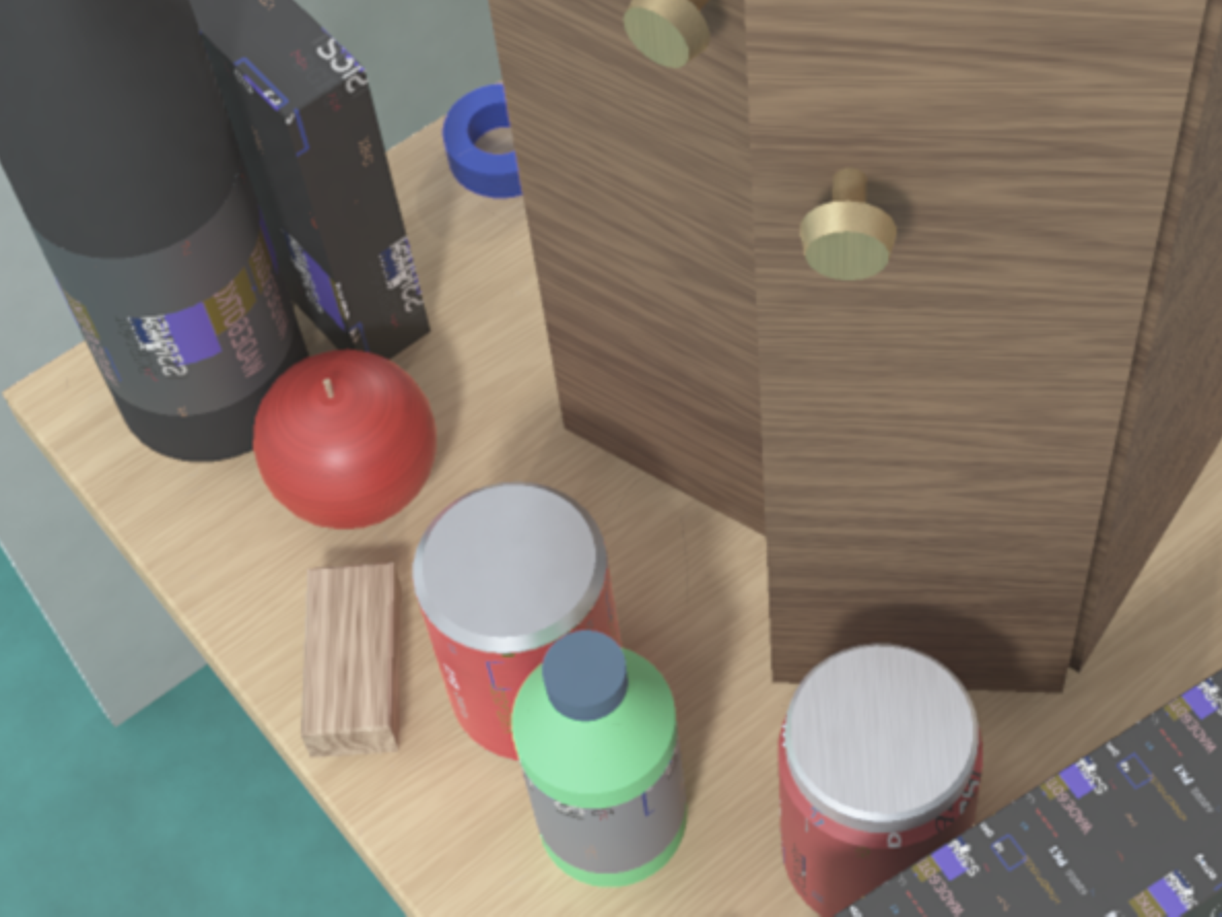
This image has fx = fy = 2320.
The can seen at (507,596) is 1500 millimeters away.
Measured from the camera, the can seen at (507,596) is 1500 millimeters away.
